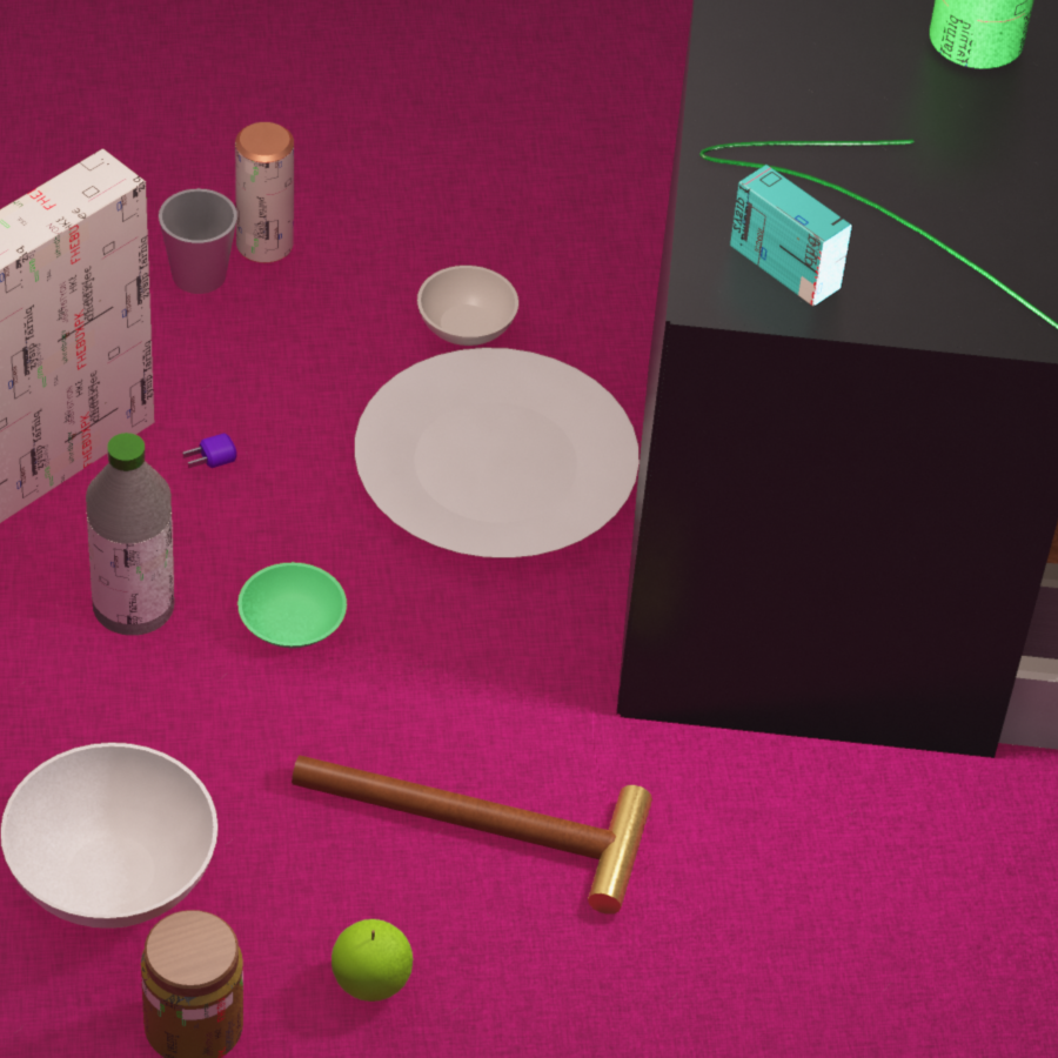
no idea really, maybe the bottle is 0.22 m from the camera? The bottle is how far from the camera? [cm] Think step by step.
Real size ≈ 6.8 cm
Edge pixels: (88, 535), (172, 532)
Apparent size = √((172 - 88)² + (535 - 532)²) = 84 px
Focal length ≈ 3360 px
Depth = focal length × real size / apparent size = 3360 × 6.8 / 84 = 272.0 cm
